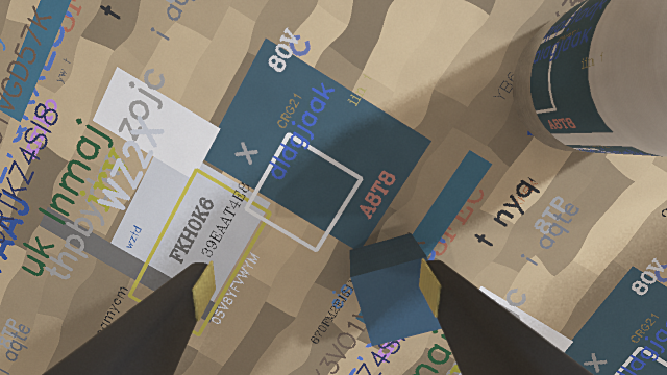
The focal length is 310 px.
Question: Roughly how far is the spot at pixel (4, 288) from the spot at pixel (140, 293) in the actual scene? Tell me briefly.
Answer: I'd say 8 cm.

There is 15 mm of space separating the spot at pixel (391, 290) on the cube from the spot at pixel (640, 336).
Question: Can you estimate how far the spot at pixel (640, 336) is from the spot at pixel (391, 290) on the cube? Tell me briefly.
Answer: About 14.8 cm, going by the photo. Is 15 mm a typo?

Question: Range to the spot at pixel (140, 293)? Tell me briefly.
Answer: Roughly 17.6 cm from the viewpoint.

